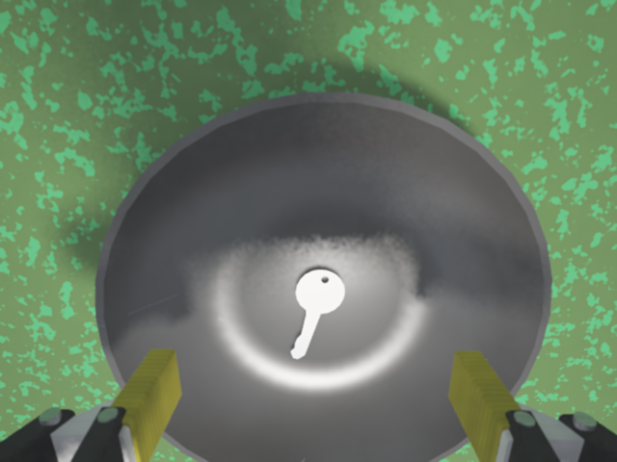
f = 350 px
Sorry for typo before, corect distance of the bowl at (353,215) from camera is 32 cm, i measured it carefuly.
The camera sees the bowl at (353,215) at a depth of 32 cm.
